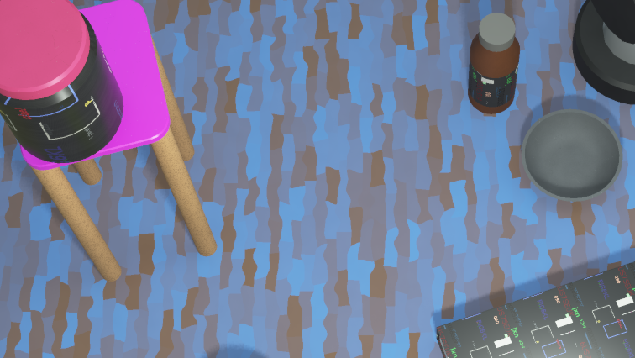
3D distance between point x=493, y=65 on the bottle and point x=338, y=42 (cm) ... 18
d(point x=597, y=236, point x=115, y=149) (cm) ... 45
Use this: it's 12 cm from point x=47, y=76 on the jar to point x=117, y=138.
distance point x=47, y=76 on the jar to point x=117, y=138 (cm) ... 12
